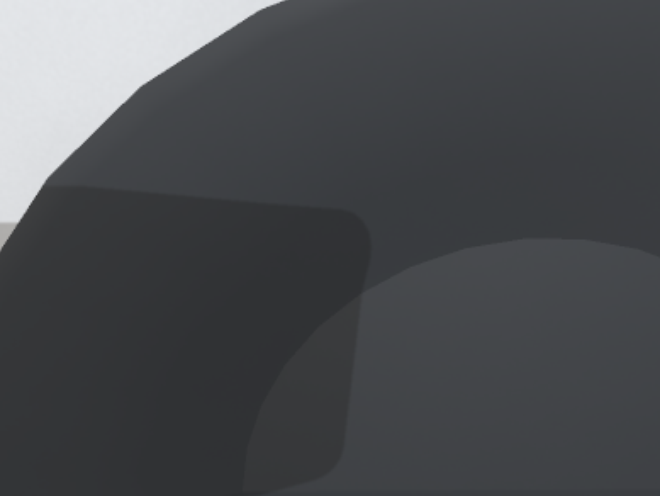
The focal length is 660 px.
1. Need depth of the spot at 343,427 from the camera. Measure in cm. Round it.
around 11 cm
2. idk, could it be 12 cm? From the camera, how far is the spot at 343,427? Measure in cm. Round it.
around 11 cm
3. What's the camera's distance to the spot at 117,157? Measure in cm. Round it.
around 8 cm
